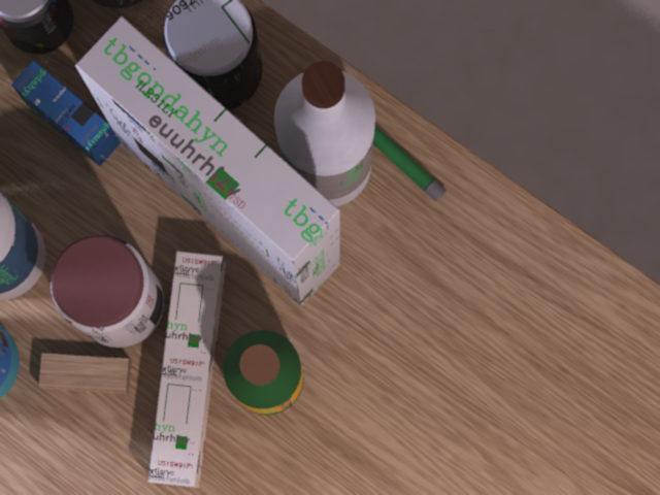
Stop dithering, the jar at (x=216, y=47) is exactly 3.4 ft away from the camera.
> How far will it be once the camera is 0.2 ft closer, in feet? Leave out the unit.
3.2
